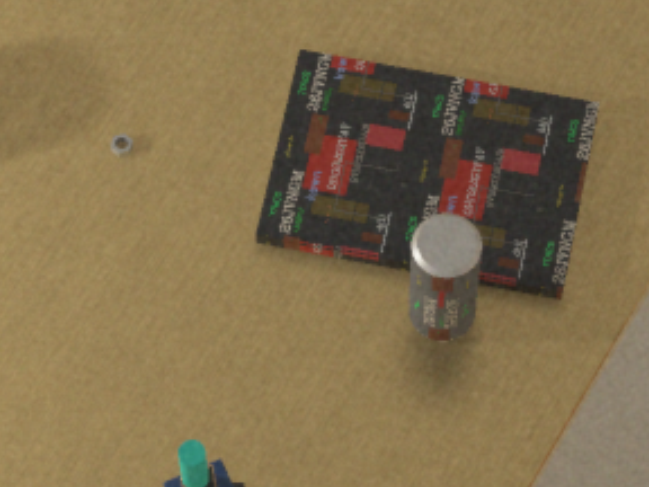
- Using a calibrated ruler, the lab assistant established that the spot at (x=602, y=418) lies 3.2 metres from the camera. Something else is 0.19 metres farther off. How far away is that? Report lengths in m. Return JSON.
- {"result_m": 3.39}
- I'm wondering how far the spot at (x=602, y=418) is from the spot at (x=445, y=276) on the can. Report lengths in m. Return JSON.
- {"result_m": 1.01}
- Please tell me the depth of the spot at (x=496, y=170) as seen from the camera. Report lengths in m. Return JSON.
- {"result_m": 2.38}
